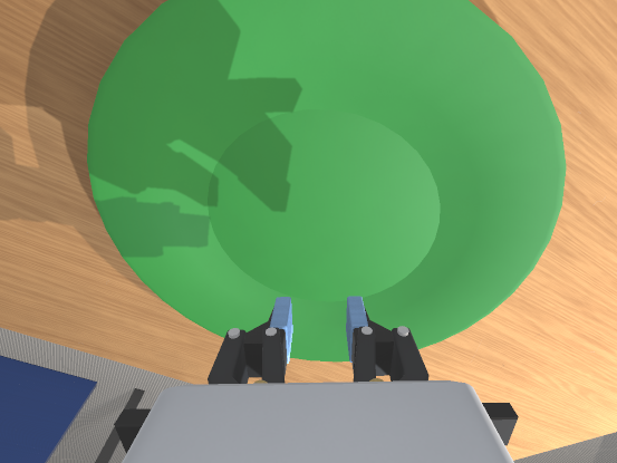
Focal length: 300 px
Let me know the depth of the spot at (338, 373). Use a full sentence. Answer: The distance from the camera to the spot at (338, 373) is 31 centimeters.
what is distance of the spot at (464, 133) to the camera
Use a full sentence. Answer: The spot at (464, 133) is at a depth of 14 centimeters.
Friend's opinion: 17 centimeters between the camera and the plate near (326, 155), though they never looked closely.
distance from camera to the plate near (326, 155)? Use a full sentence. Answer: The depth of the plate near (326, 155) is 16 centimeters.
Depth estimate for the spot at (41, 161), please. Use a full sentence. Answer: The z-distance from the camera to the spot at (41, 161) is 19 centimeters.
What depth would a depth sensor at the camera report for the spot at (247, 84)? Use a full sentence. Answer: Measured from the camera, the spot at (247, 84) is 14 centimeters away.
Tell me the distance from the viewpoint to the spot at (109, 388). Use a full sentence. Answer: The distance from the camera to the spot at (109, 388) is 188 centimeters.
